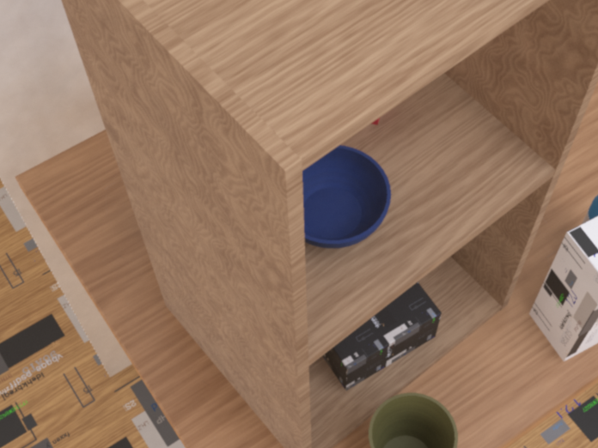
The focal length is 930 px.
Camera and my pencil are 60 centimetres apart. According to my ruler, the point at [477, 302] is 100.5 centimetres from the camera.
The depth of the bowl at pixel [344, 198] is 75.9 centimetres.
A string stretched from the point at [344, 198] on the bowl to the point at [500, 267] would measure 26.6 centimetres.
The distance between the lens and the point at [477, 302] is 100.5 centimetres.
